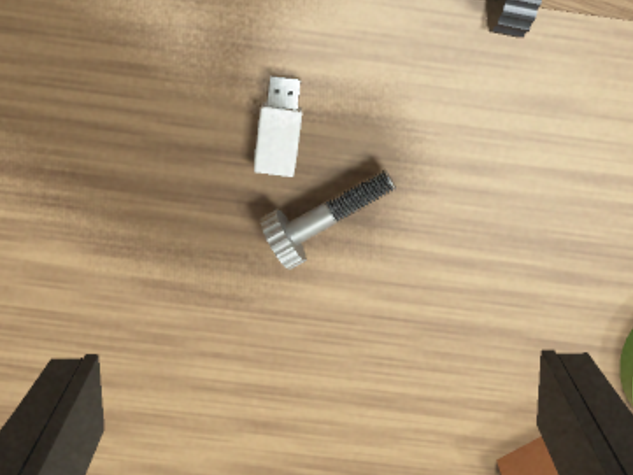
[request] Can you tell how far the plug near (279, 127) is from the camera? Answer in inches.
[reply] Approx. 15 in.
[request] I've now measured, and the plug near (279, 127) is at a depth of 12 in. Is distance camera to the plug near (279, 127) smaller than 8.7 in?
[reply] No.
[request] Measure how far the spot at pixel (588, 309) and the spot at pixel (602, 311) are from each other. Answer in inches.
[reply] Approx. 0.2 in.
